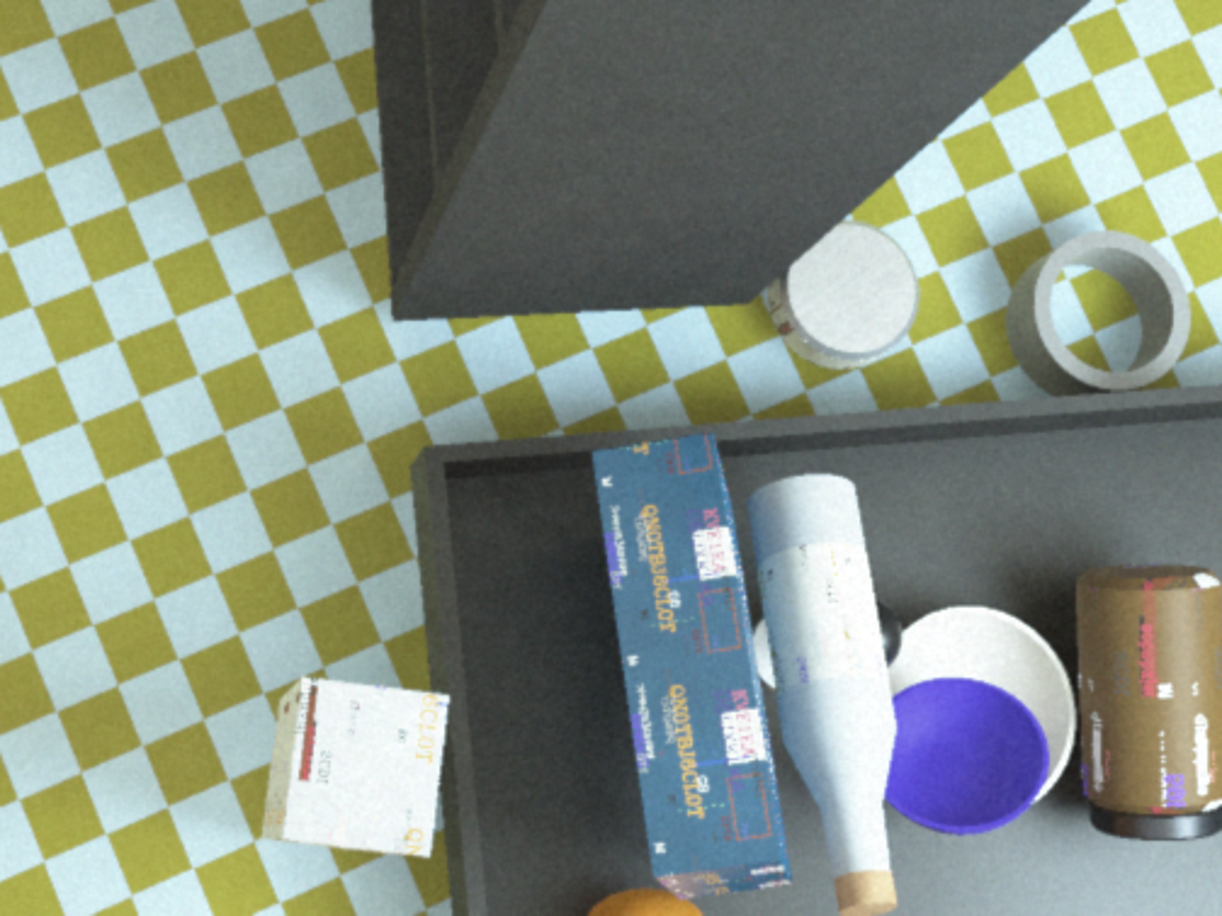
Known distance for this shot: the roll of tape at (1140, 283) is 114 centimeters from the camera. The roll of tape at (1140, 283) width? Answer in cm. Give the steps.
Distance from the camera = 114.0 cm (from the question)
Edges: (1006, 313), (1189, 313)
Size in the image = 1189 - 1006 = 183 px
Focal length ≈ 2410 px
True size = distance from the camera · size in the image / focal length = 114.0 · 183 / 2410 = 8.7 cm
